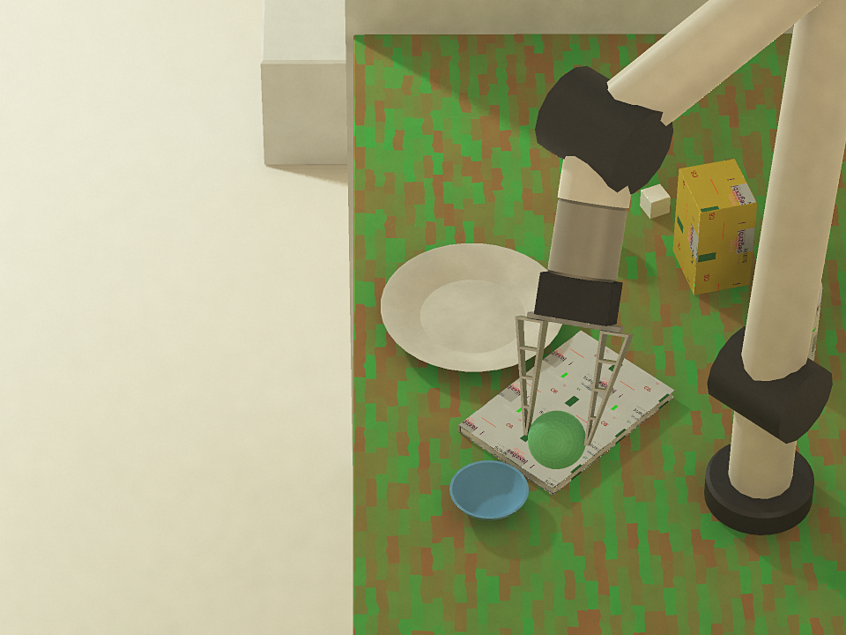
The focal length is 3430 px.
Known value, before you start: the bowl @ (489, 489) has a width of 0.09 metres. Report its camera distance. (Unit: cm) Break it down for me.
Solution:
True size ≈ 9.0 cm (as stated)
Endpoints: (449, 490), (528, 490)
Size in the image = 528 - 449 = 79 px
Depth = focal length · true size / size in the image = 3430 · 9.0 / 79 = 390.8 cm
